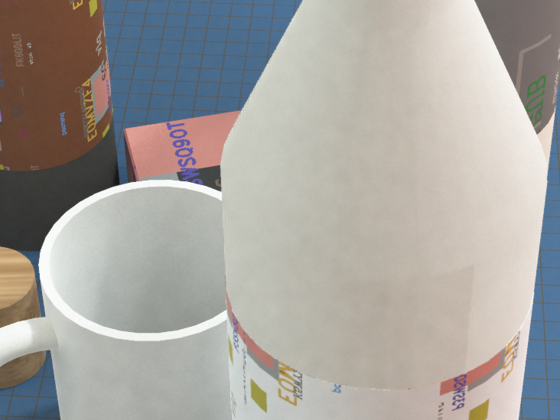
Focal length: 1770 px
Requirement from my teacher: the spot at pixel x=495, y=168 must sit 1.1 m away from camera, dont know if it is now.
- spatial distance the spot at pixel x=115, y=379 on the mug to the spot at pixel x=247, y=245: 0.129 m
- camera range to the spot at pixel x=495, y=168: 0.386 m
